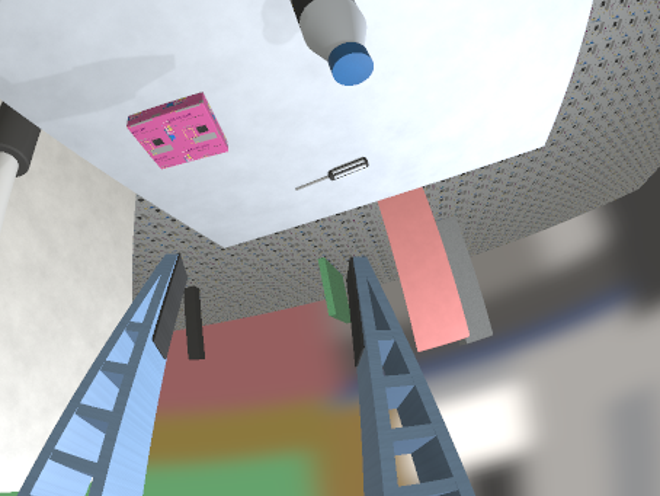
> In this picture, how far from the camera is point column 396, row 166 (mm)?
658mm.
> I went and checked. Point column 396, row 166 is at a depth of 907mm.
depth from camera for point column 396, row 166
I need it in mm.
907mm.
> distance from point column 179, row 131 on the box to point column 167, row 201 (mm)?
309mm.
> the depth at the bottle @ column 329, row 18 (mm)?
289mm.
